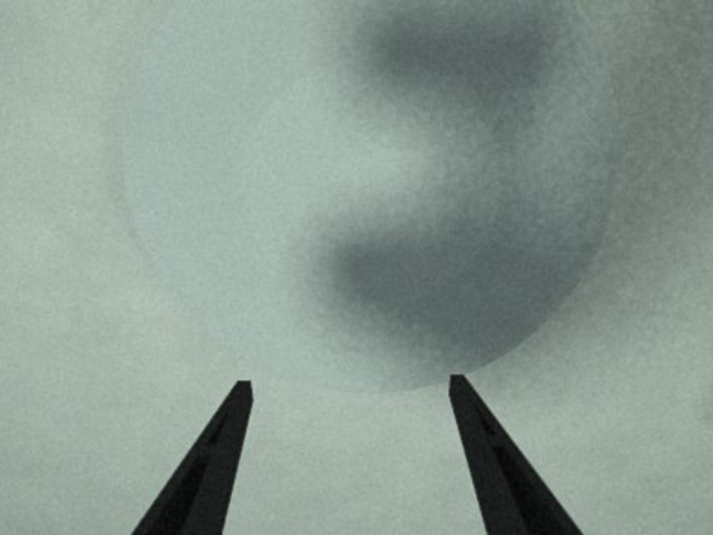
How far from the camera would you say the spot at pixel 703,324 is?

Approx. 26.7 centimeters

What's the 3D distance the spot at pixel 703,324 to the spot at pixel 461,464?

Approx. 18.6 centimeters

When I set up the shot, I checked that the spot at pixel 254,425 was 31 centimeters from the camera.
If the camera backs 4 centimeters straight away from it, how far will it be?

35 centimeters

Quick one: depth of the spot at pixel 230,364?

Approx. 28.5 centimeters

